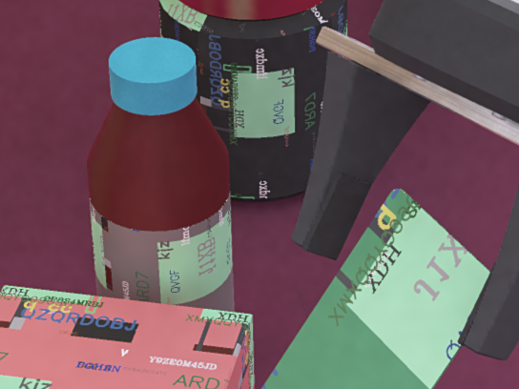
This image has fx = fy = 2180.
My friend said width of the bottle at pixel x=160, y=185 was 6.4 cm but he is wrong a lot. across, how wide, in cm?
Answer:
4.9 cm
